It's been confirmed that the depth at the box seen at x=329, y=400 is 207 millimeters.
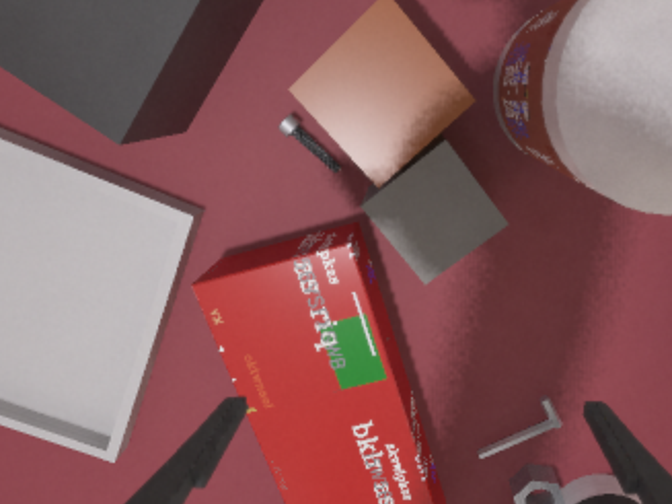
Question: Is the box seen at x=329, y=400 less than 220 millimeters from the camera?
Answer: Yes

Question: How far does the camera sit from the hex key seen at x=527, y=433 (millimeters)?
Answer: 233 millimeters

